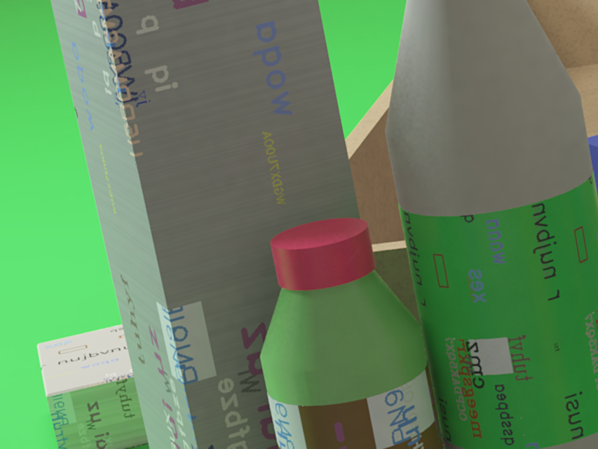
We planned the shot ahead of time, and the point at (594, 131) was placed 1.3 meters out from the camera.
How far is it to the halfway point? 0.65 meters
